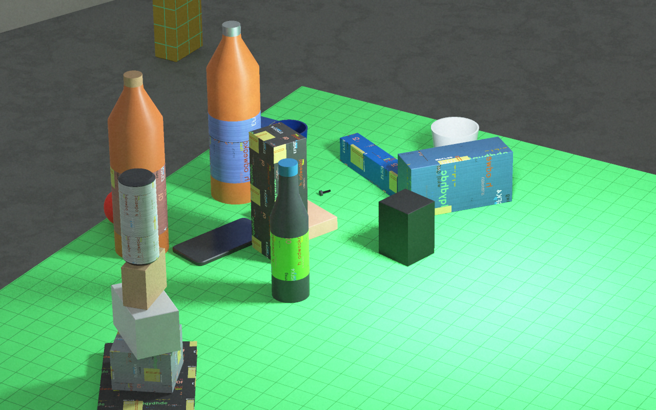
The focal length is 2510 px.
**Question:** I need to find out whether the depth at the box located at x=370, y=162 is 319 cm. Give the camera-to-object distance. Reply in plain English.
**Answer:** In camera coordinates, the box located at x=370, y=162 has a depth of 427 cm.

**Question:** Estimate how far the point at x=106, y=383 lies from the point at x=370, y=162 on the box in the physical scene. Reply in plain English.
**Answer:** The 3D distance between the point at x=370, y=162 on the box and the point at x=106, y=383 comes to 78 cm.

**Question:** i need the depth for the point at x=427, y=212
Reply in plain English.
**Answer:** Seen from the camera, the point at x=427, y=212 lies at a depth of 401 cm.

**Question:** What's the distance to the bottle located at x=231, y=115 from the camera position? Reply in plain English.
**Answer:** The bottle located at x=231, y=115 is at a depth of 415 cm.

